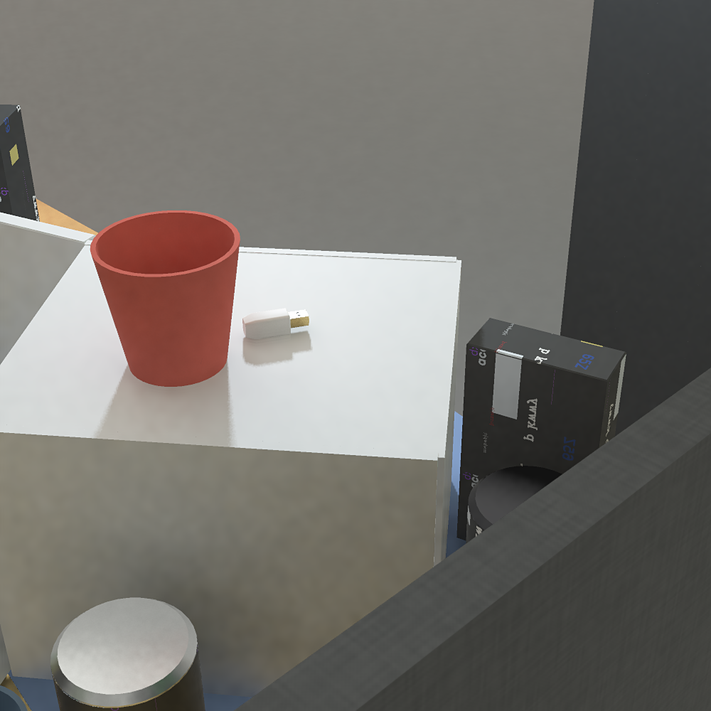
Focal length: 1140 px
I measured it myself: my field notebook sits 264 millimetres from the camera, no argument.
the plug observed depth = 678 millimetres
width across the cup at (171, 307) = 70 millimetres
